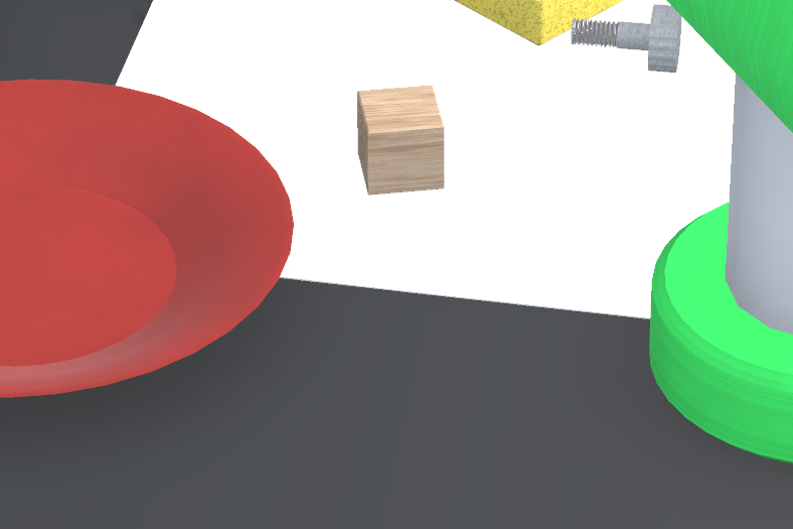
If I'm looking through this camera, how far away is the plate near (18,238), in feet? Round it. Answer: 5 ft
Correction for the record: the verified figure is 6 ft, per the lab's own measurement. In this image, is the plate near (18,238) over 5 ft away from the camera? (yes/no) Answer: Yes
